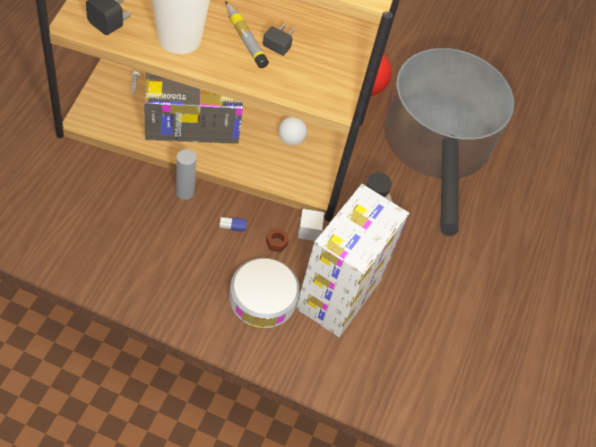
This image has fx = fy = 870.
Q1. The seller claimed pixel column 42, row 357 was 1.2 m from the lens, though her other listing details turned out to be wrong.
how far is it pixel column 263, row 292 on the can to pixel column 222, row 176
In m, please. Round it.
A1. 0.19 m.

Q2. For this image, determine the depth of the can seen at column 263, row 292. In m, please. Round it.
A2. 1.06 m.

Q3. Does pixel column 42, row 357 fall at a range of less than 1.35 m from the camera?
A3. No.

